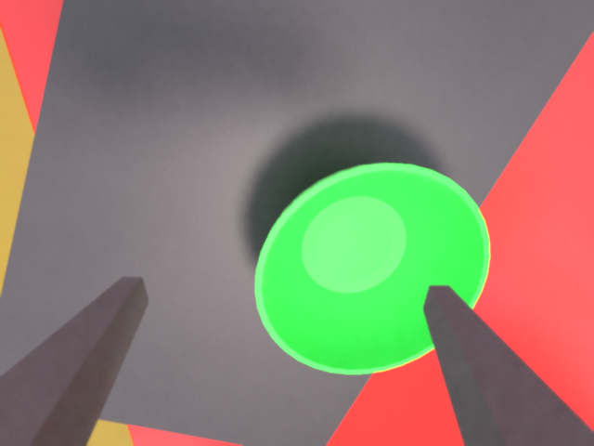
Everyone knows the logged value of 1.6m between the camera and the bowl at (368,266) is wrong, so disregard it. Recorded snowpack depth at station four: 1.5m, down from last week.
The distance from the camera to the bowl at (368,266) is 0.222m.
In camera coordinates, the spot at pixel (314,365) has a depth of 0.196m.
